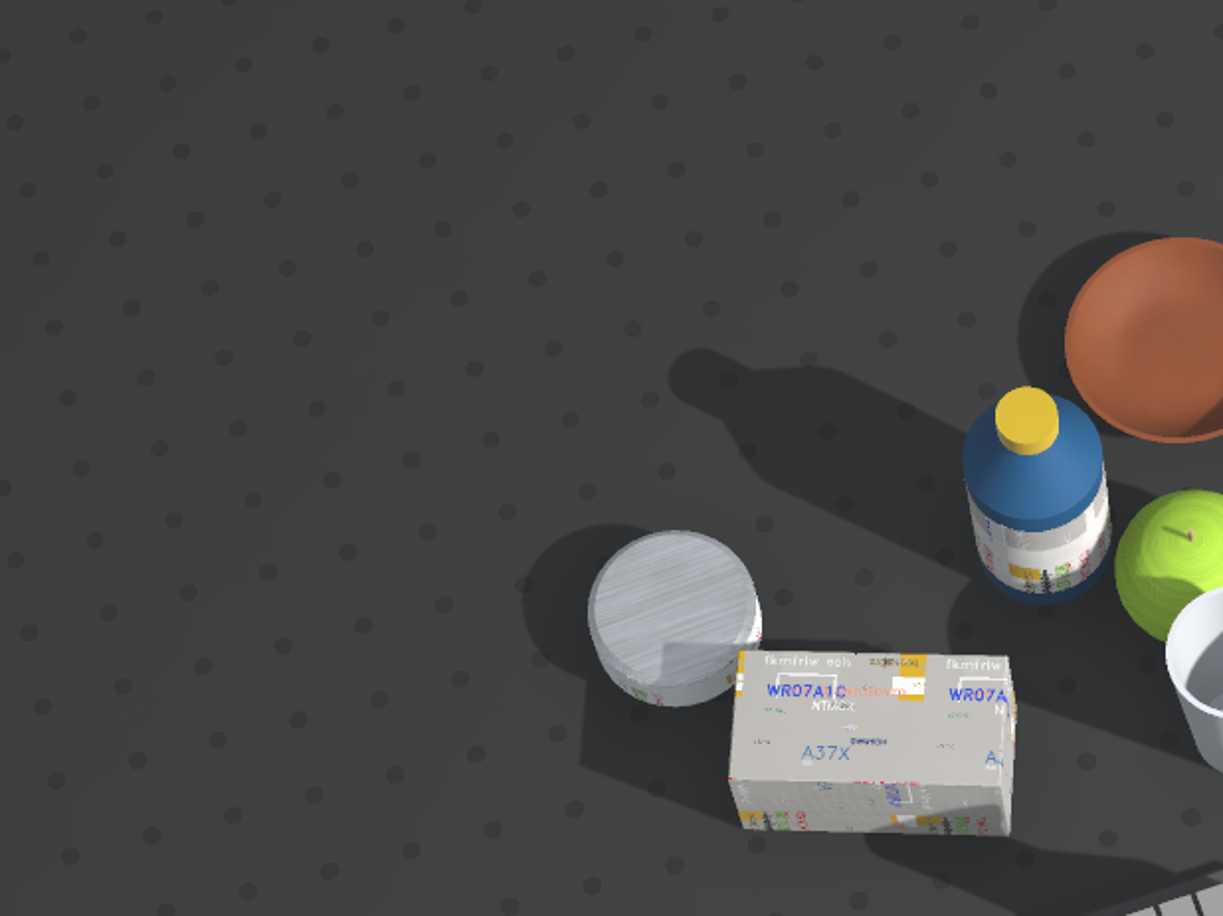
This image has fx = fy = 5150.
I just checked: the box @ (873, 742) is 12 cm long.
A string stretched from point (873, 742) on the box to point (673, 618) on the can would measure 12 cm.
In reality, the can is 7 cm wide.
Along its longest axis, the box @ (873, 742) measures 12 cm.
